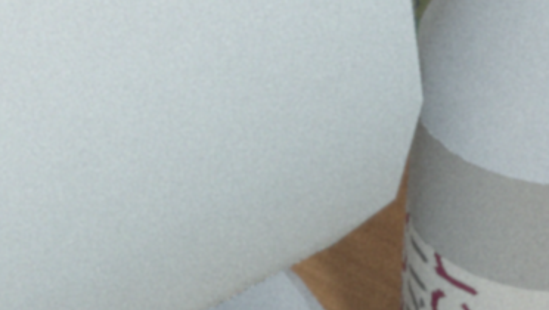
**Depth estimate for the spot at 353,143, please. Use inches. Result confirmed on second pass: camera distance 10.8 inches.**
10.8

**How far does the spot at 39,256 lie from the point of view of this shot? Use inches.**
9.7

